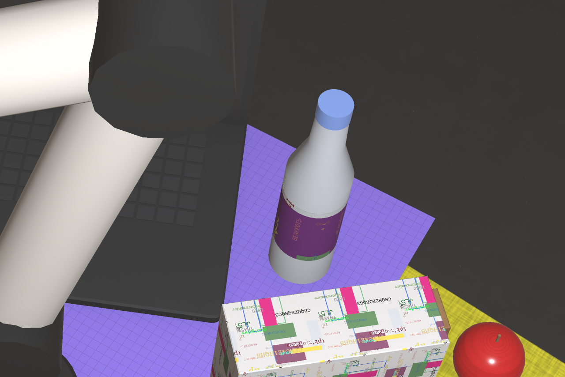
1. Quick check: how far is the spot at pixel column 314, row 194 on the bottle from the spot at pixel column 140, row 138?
Somewhere around 369 millimetres.
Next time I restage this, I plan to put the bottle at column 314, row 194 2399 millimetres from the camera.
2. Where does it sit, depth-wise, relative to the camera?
1234 millimetres.
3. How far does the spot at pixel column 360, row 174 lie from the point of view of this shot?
The spot at pixel column 360, row 174 sits about 2237 millimetres away.
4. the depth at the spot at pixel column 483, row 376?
About 1263 millimetres from the camera.
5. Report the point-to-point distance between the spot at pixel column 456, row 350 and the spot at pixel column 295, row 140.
About 1011 millimetres, straight-line.
